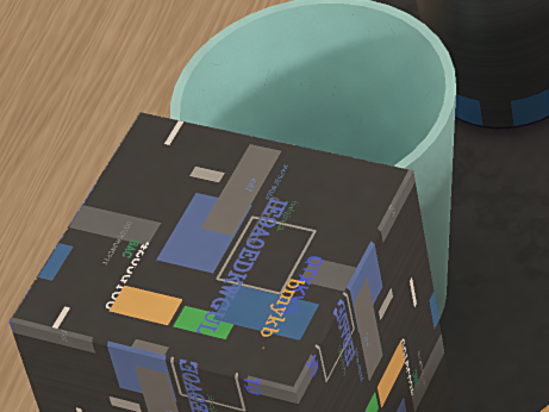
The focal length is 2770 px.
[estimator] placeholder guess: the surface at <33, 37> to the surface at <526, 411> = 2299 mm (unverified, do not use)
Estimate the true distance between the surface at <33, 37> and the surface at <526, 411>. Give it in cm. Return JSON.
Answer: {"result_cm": 147.6}
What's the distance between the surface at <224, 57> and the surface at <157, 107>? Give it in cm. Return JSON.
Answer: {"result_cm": 135.8}
